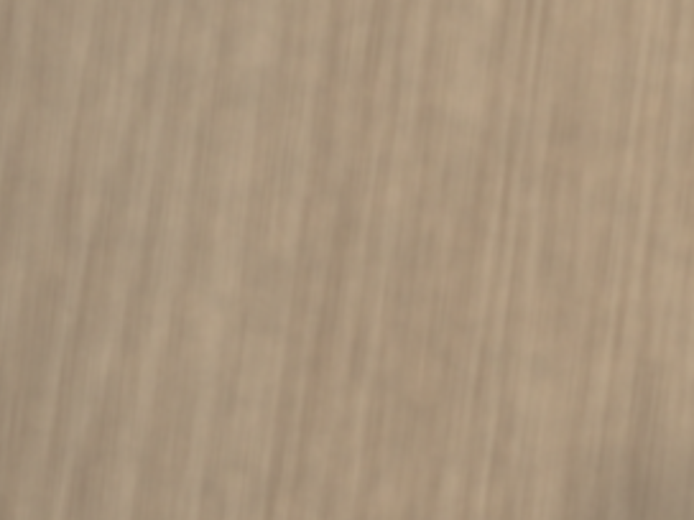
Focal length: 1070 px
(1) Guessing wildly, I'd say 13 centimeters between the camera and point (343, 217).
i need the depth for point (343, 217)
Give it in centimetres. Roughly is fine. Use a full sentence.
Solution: In camera coordinates, point (343, 217) has a depth of 16 centimeters.
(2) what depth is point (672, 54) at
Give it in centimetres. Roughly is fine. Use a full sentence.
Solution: Point (672, 54) has a depth from the camera of 15 centimeters.
